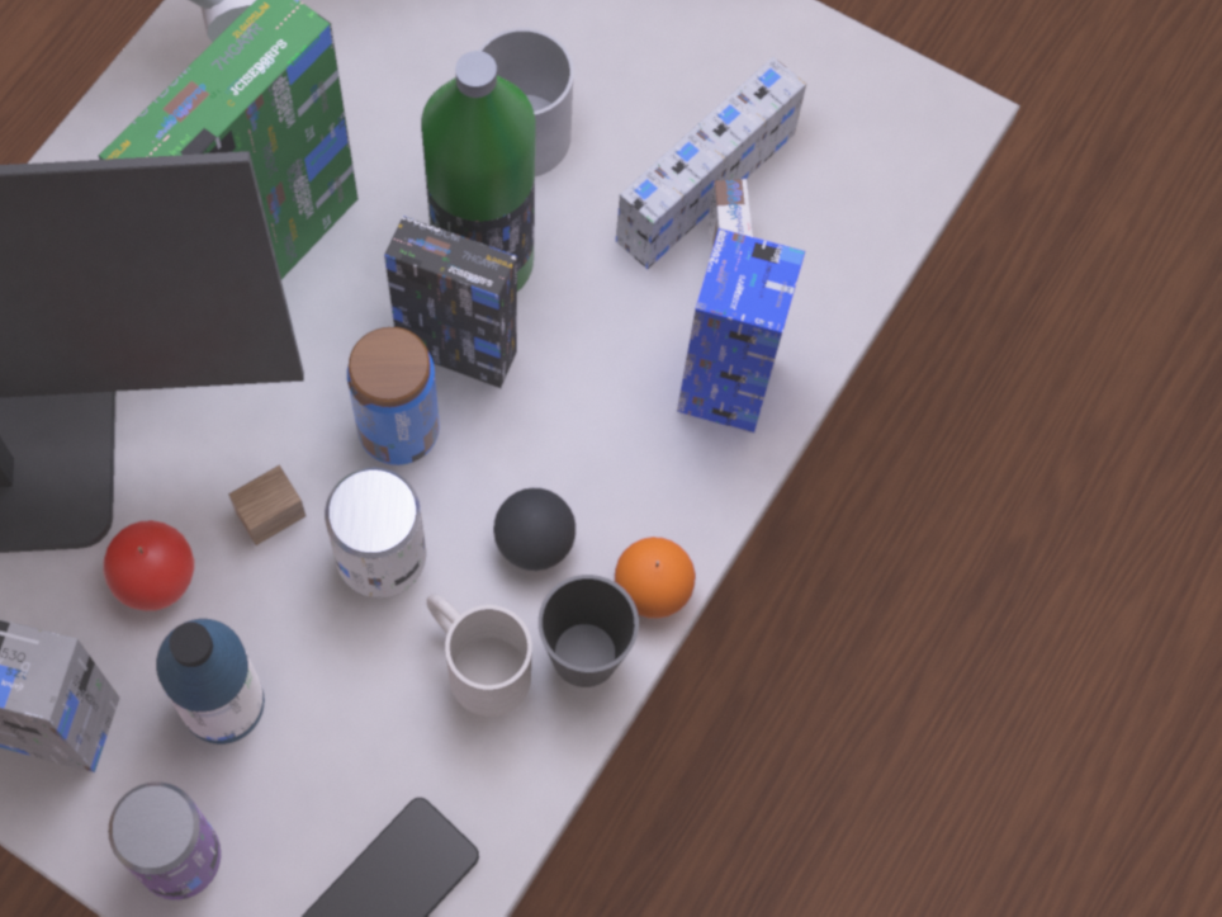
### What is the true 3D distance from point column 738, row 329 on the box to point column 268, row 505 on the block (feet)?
1.3 ft

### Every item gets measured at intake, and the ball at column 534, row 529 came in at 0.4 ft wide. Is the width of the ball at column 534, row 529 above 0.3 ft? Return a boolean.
true

